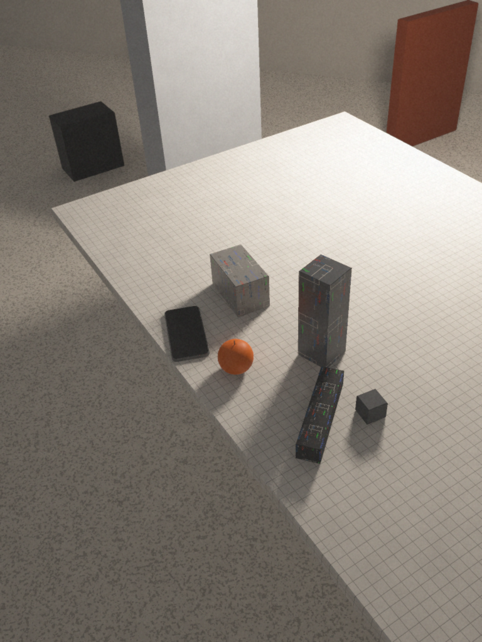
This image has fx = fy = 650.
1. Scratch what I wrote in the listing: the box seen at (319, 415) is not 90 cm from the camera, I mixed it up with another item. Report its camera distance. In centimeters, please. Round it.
111
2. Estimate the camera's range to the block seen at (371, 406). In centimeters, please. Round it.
112
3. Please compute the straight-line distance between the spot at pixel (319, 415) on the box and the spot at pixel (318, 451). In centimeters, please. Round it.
7
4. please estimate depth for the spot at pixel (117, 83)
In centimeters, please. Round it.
406
